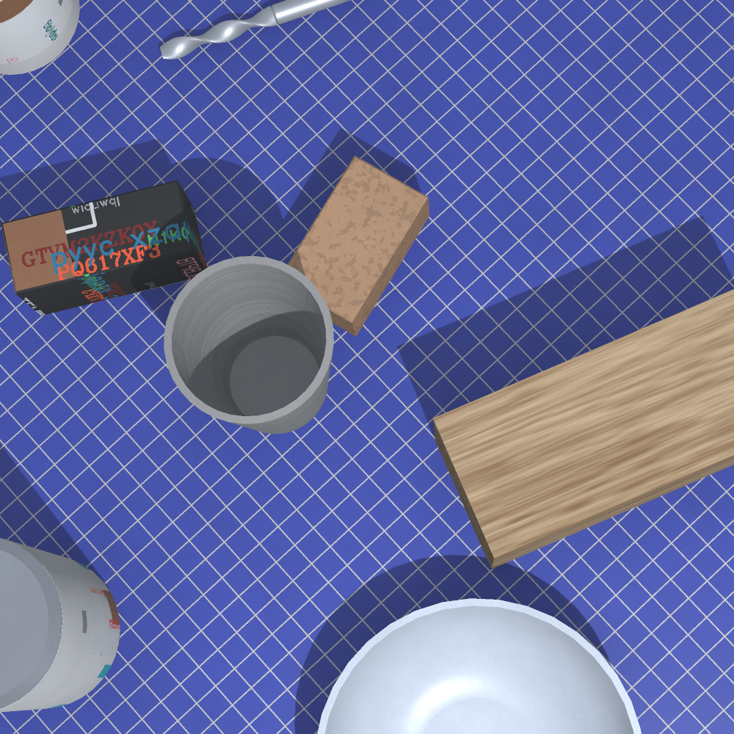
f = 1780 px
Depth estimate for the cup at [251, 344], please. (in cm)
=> approximately 79.2 centimetres
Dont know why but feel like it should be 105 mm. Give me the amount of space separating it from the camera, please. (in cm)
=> approximately 79.2 centimetres
